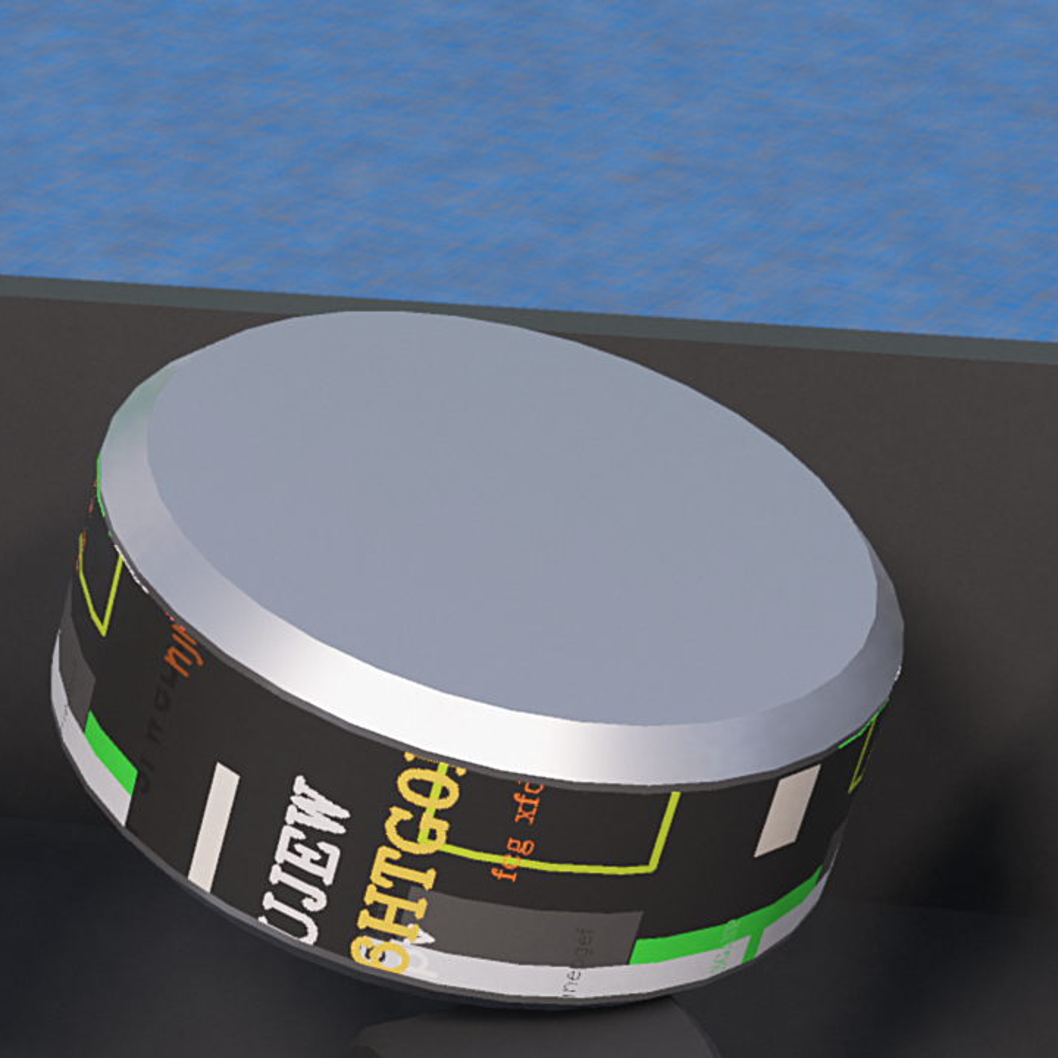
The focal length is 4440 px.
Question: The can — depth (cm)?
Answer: 42.9 cm

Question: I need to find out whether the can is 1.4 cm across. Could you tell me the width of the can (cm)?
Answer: 8.2 cm

